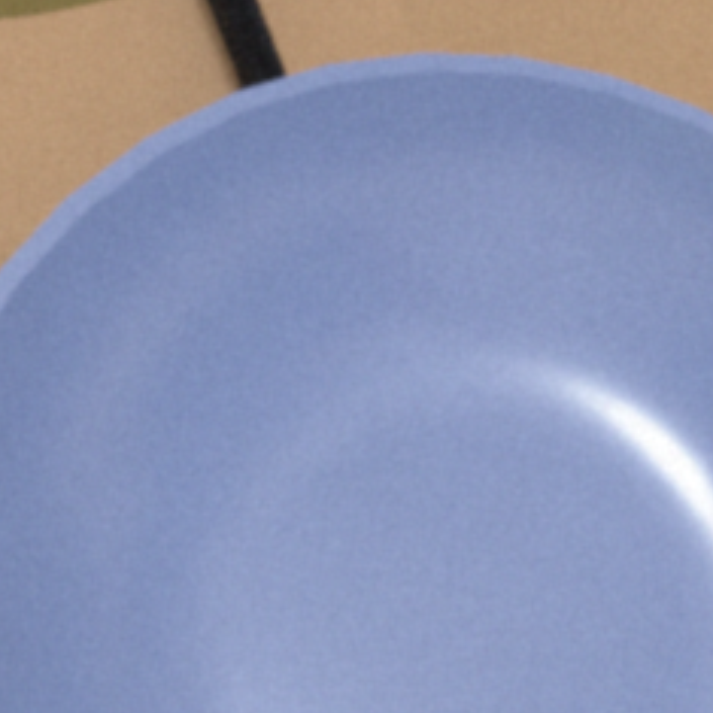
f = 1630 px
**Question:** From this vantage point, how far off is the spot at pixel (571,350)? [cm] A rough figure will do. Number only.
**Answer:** 26

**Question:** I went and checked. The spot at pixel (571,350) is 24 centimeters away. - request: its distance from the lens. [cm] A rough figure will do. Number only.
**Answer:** 24

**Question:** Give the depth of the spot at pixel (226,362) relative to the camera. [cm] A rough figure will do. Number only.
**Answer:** 22

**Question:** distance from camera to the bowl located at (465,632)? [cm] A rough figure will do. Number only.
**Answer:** 23

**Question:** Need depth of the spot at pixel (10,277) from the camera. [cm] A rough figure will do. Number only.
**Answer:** 20

